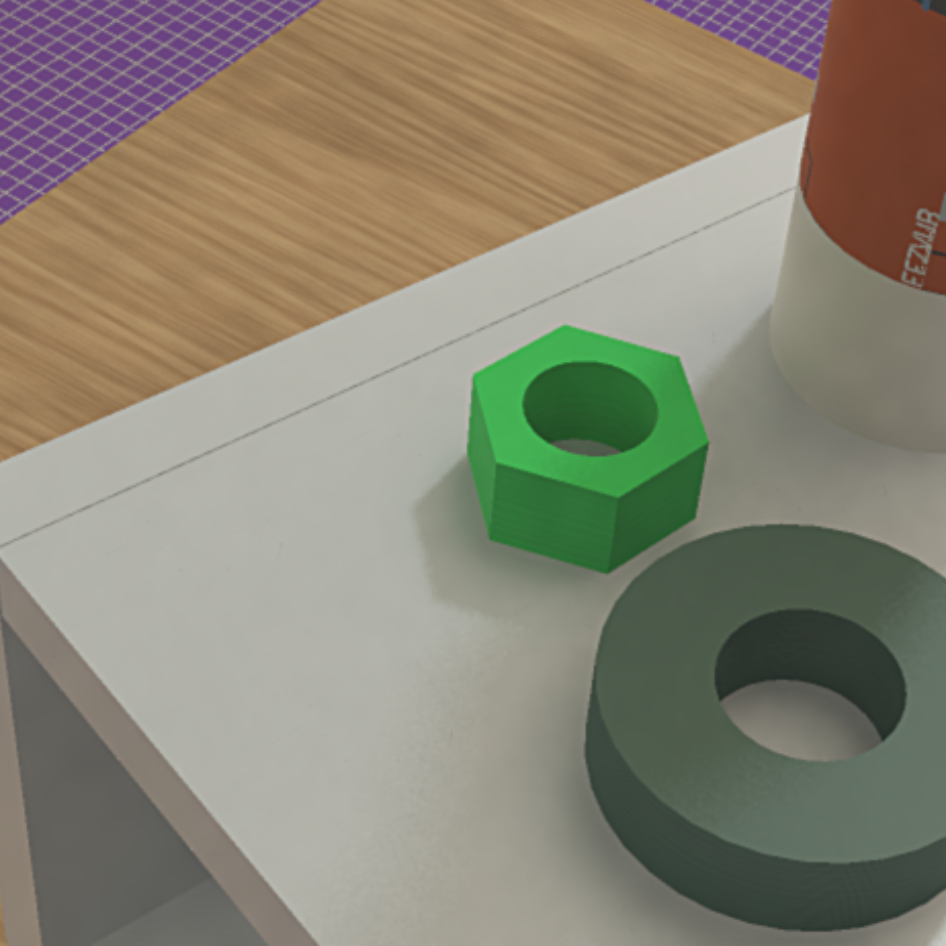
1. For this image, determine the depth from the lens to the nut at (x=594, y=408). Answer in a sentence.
It's roughly 44.5 centimetres from the lens.
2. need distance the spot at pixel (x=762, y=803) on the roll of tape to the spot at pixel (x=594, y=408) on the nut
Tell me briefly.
About 10 centimetres apart.
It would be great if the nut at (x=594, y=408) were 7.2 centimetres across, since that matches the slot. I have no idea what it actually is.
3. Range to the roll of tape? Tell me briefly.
Looks like 37.4 centimetres.
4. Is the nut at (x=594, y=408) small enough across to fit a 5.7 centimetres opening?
Yes
